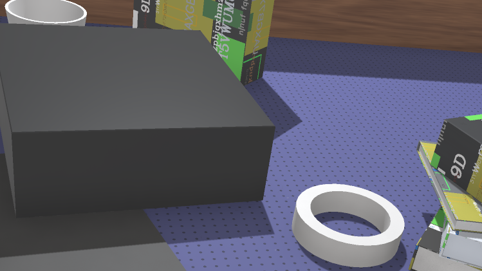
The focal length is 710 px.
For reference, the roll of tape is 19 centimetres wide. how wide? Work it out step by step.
Actual size = 19.0 cm (given)
No estimate is needed, so the answer is 19.0 cm.
